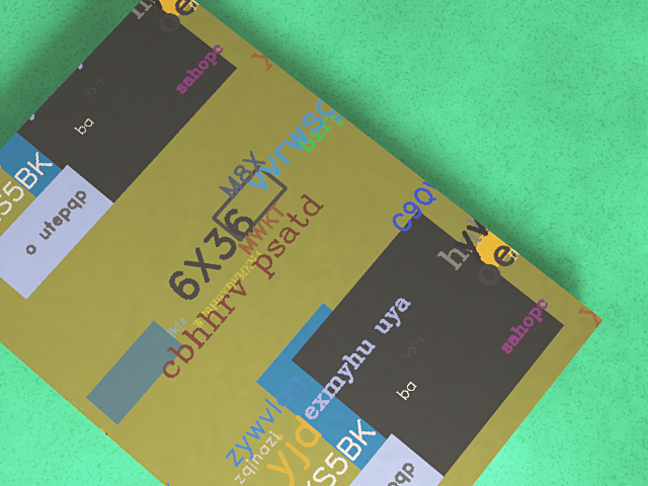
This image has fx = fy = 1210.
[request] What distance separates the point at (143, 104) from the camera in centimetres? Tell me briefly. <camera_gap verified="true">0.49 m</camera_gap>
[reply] The depth is 49 centimeters.
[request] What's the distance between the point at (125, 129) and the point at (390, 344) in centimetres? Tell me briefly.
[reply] 13.7 centimeters
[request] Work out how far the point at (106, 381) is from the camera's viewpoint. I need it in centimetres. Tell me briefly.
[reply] The camera is 46.2 centimeters from the point at (106, 381).
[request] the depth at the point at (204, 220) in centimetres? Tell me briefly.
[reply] That's 47.8 centimeters.
